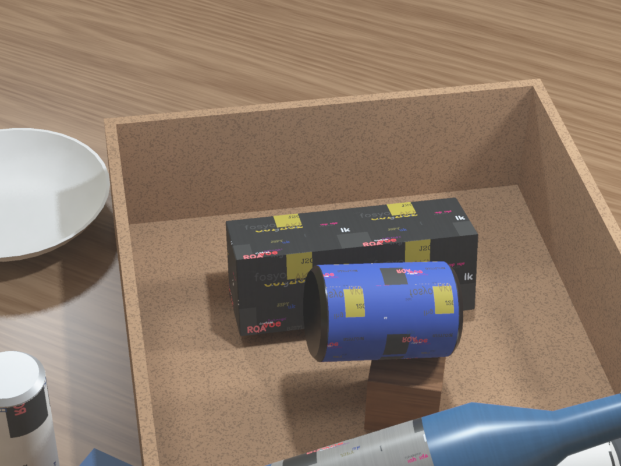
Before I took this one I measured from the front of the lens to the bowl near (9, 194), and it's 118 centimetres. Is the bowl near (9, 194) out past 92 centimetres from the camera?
yes
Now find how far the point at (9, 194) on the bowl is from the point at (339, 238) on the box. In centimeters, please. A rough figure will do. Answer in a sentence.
I get 32 centimetres.
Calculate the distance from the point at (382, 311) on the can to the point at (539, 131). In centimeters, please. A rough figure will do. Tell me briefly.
Straight line: 28 centimetres.
